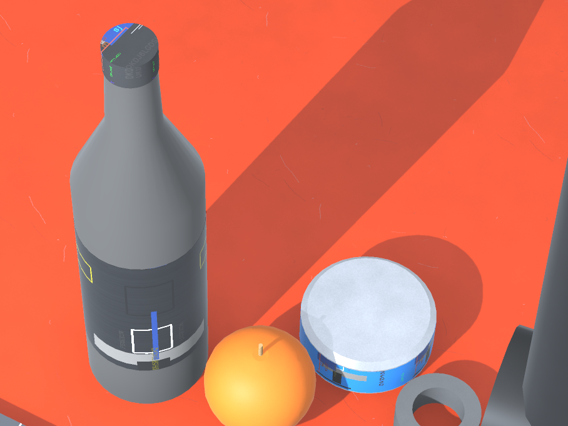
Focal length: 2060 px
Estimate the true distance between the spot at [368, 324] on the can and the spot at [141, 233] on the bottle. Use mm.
205
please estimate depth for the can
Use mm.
1275
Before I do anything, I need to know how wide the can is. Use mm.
83
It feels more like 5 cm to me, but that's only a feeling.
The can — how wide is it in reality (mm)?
83
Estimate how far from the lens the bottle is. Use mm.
1131
